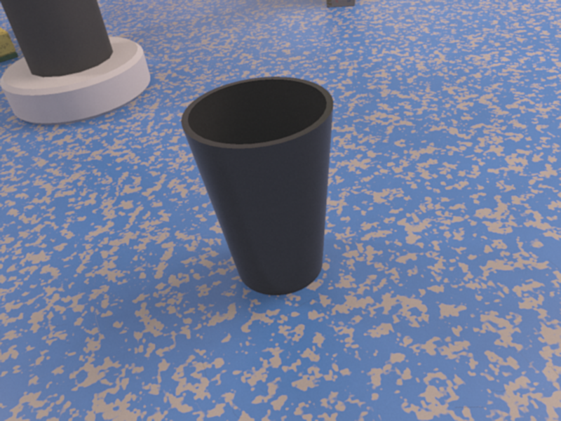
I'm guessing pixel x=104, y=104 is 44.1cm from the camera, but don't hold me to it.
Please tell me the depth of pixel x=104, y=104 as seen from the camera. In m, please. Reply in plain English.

0.453 m, roughly.

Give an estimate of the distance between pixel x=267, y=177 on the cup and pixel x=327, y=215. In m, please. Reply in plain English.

That's roughly 0.111 m.

